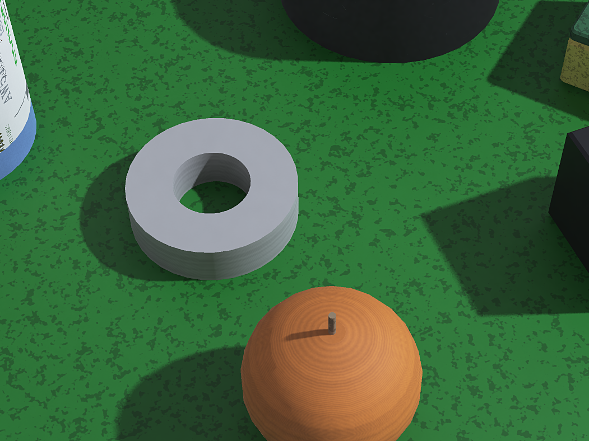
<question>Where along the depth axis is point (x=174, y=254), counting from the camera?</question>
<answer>~0.5 metres.</answer>
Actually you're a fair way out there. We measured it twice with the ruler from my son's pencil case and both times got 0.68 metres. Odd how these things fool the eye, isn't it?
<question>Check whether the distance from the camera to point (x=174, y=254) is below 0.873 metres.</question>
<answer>Yes.</answer>
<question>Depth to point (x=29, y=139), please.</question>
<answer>~0.747 metres.</answer>
